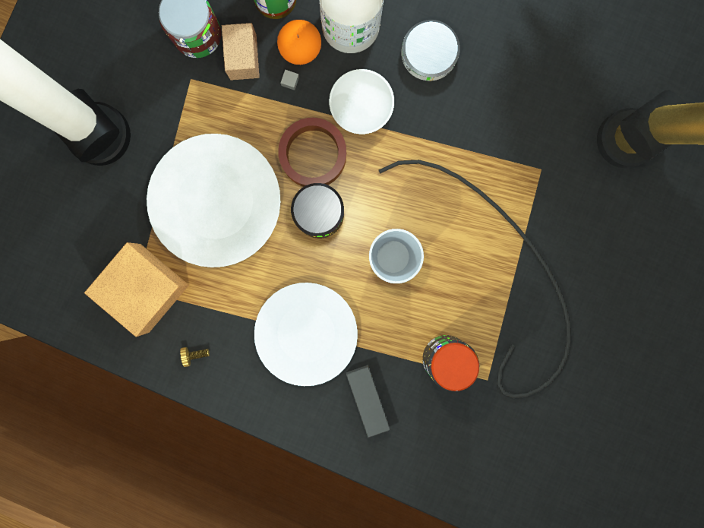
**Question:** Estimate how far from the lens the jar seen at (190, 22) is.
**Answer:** 1.23 m

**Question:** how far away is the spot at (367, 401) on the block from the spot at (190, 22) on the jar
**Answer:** 0.6 m

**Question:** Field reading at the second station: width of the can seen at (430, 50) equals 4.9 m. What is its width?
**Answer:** That 4.9 m doesn't fit this picture. I'd estimate 0.08 m.

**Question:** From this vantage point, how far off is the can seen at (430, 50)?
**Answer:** 1.32 m

